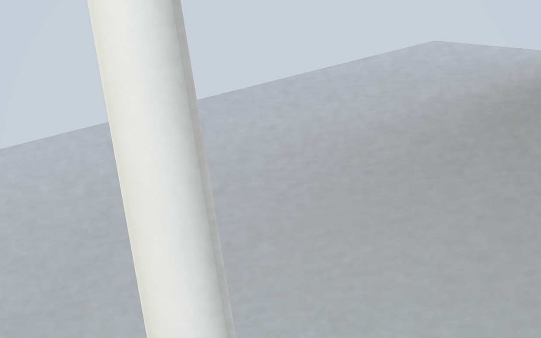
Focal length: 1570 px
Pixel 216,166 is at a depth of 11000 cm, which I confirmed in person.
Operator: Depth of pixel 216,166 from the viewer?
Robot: 11000 cm can't be right. It looks like about 526.9 cm.
